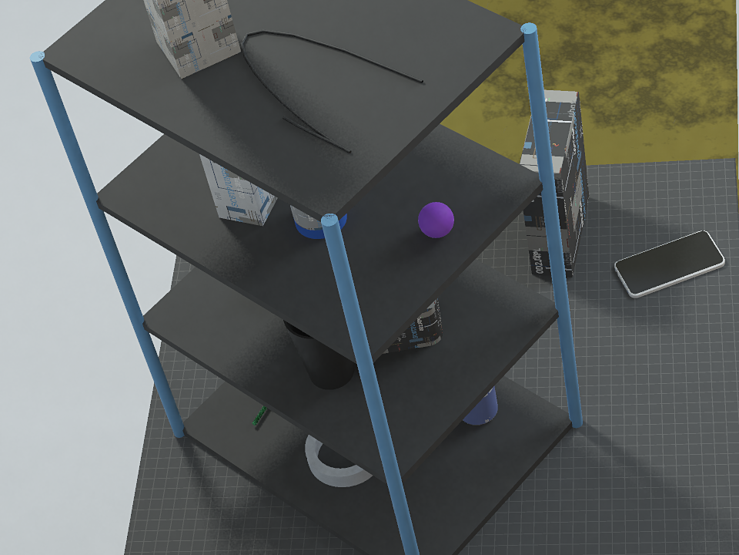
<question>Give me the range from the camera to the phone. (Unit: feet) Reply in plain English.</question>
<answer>Seen from the camera, the phone lies at a depth of 9 ft.</answer>
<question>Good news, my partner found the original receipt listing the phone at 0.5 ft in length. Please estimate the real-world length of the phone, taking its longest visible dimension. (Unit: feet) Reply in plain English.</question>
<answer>The span of the phone along its longest direction is 0.5 ft.</answer>
